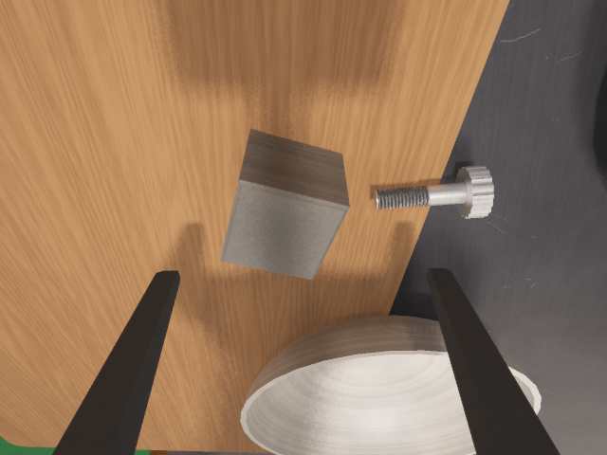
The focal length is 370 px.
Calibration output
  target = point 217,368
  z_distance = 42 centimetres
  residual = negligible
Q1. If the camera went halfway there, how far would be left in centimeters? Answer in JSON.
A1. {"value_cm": 21}

